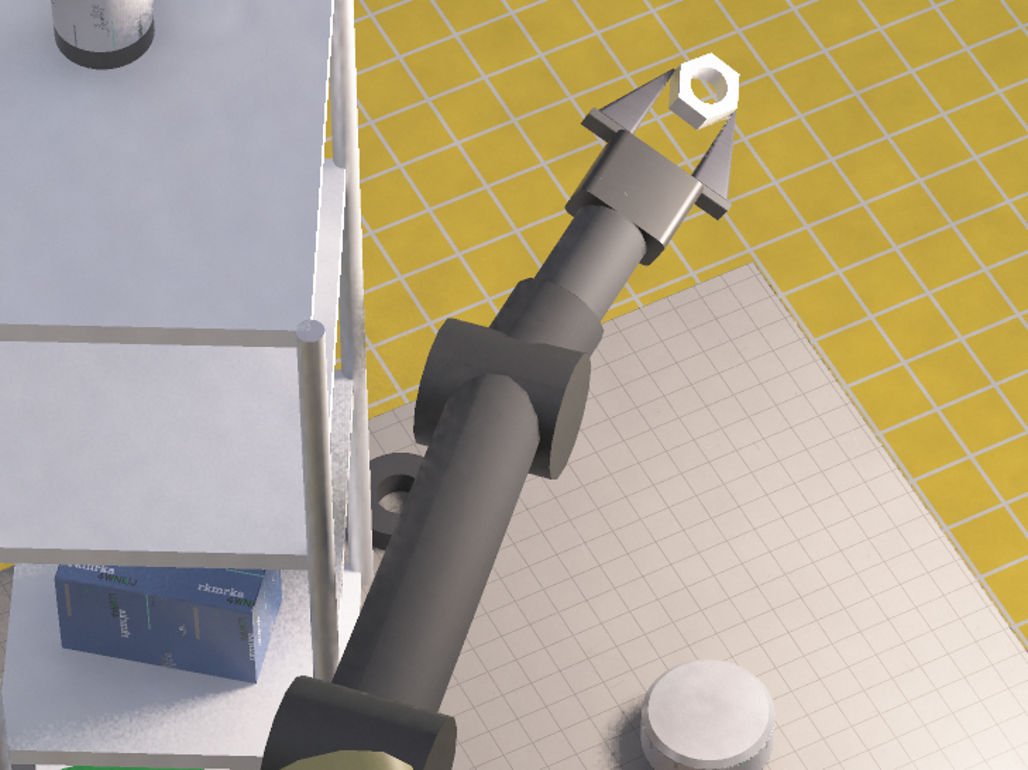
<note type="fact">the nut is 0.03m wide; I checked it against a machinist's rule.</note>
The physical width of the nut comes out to 0.03m.
